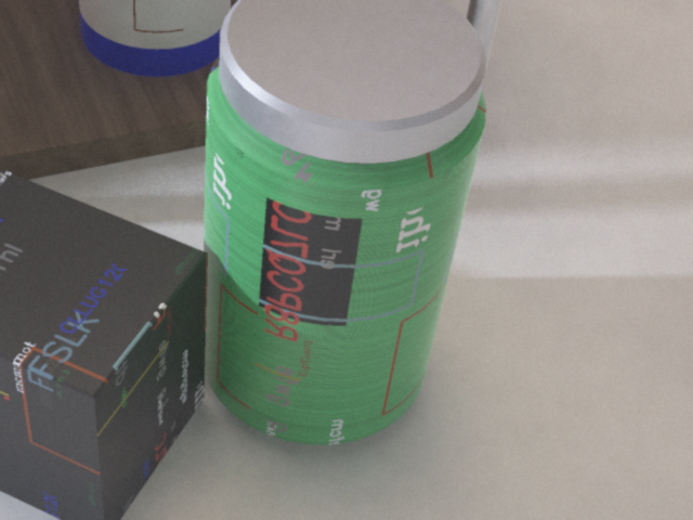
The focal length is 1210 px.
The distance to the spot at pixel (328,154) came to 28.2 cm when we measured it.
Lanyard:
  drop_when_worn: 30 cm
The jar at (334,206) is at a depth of 29 cm.
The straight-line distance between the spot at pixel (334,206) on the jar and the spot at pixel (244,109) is 3.1 cm.
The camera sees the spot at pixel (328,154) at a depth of 28.2 cm.
